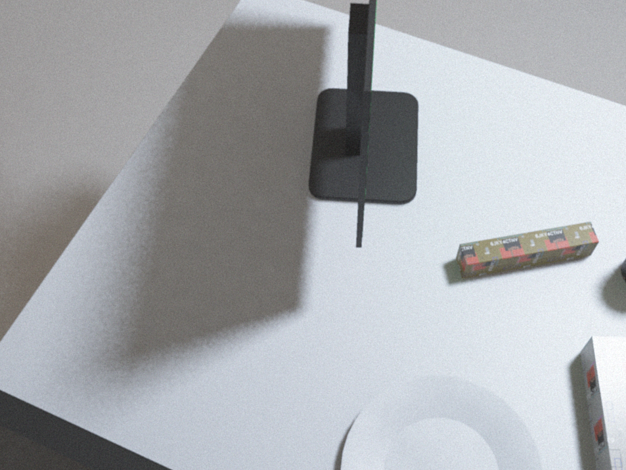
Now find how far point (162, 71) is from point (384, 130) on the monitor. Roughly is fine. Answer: 1.35 m
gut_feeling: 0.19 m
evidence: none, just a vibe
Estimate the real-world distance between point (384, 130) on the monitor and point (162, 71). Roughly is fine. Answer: 1.35 m
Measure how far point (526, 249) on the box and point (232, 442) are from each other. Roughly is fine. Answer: 0.49 m
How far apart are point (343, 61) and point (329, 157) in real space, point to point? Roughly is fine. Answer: 0.21 m
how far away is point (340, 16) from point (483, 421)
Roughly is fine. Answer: 0.77 m
